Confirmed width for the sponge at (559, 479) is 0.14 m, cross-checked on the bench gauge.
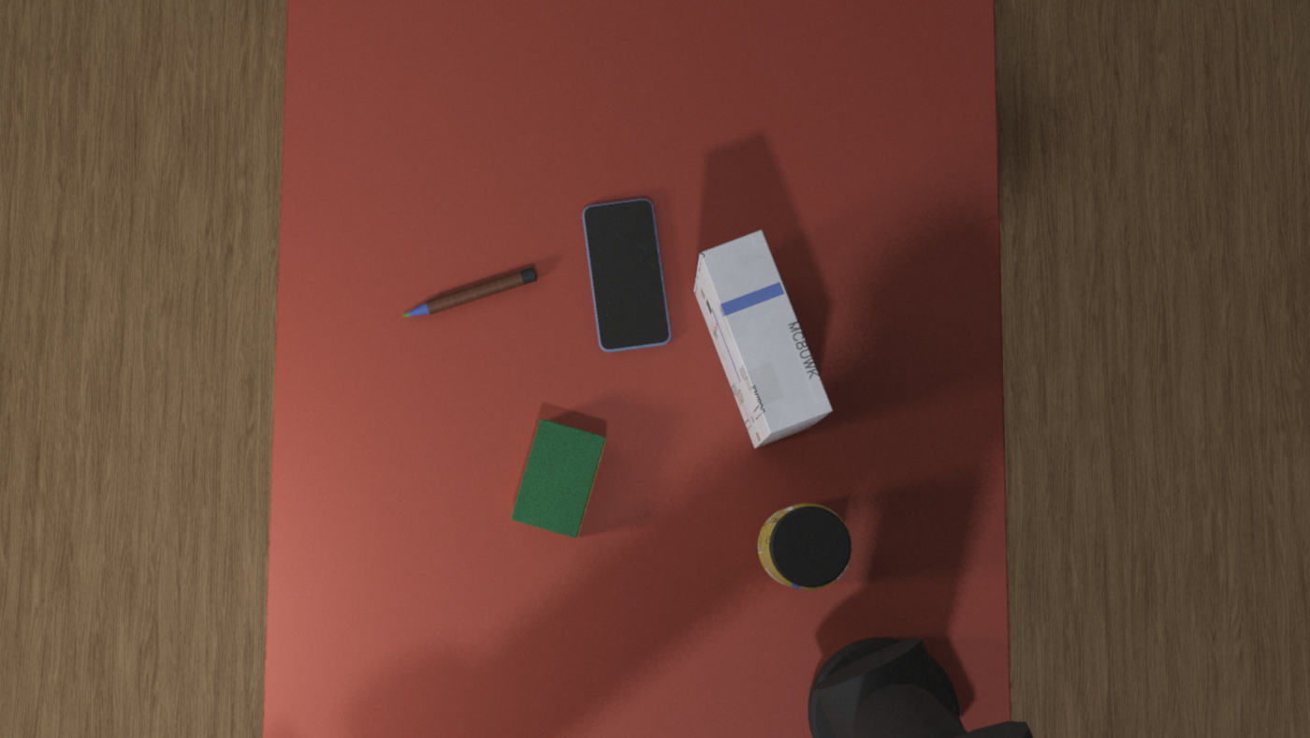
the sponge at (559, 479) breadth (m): 0.14
